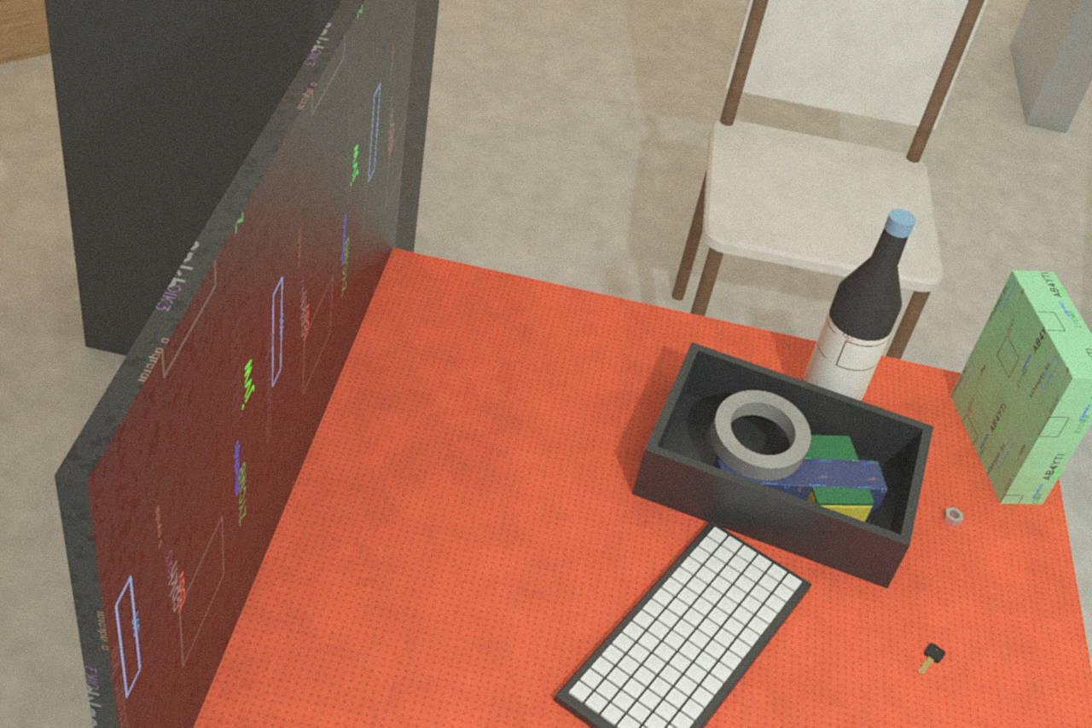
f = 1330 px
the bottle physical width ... 0.07 m
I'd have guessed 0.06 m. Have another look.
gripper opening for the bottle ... 0.07 m
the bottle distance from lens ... 1.52 m
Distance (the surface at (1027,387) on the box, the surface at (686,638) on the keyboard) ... 0.52 m
